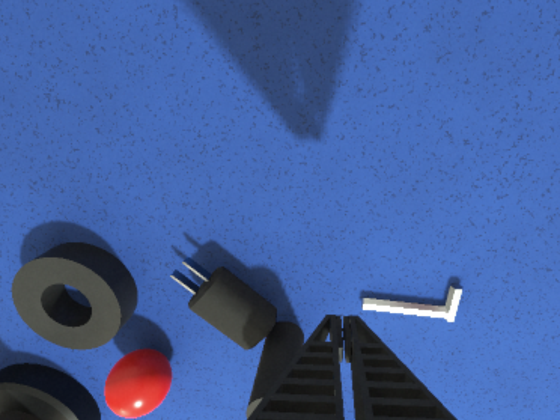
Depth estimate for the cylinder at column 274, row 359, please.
20.1 centimeters
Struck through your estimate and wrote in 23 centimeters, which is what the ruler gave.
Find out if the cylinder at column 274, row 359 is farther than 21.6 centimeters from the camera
yes
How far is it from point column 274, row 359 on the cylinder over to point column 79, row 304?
16.4 centimeters
